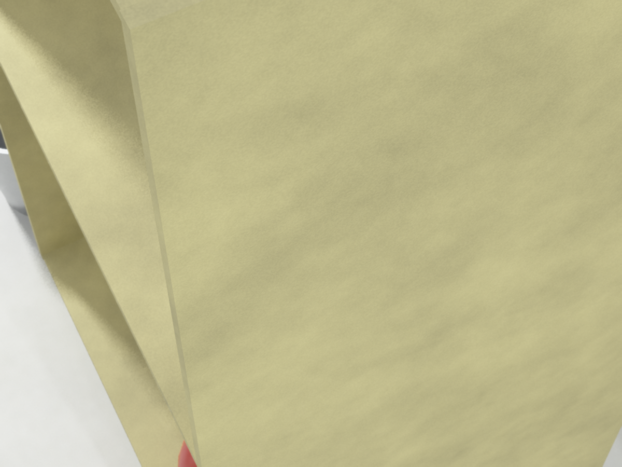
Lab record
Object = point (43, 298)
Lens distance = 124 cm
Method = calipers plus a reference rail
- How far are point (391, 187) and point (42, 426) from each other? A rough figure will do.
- 65 cm
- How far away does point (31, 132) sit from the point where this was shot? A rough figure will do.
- 111 cm
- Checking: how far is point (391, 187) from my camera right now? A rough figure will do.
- 61 cm
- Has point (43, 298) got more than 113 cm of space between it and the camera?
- yes
